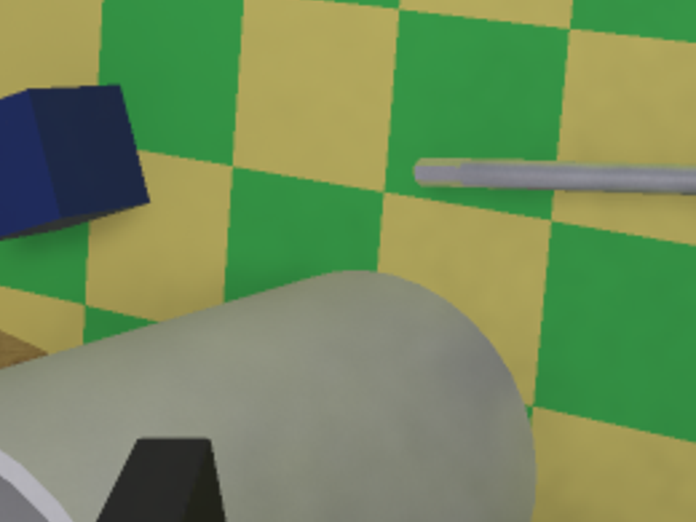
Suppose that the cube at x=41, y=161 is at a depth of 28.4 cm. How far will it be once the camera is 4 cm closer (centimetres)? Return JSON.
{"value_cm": 24.4}

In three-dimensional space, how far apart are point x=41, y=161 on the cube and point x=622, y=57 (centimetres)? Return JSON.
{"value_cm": 11.8}

